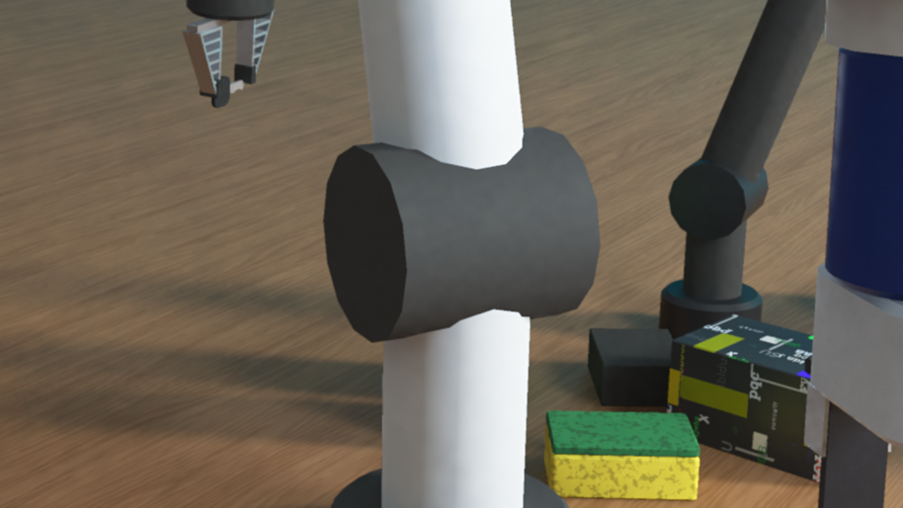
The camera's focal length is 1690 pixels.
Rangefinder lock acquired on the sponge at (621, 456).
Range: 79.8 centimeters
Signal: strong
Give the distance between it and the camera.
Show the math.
Depth = 79.8 cm, as given
There's nothing to calculate: the depth is 79.8 cm.
